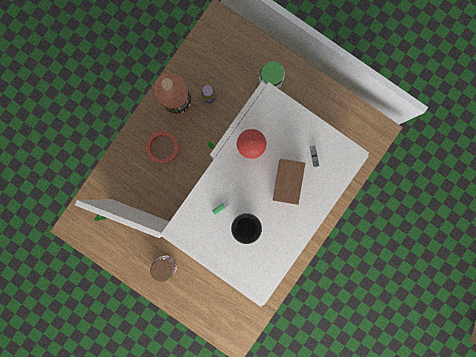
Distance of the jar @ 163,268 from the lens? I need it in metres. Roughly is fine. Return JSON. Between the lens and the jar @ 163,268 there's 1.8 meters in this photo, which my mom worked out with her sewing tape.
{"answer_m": 1.8}

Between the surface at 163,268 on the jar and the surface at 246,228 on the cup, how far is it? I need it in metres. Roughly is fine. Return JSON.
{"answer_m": 0.4}

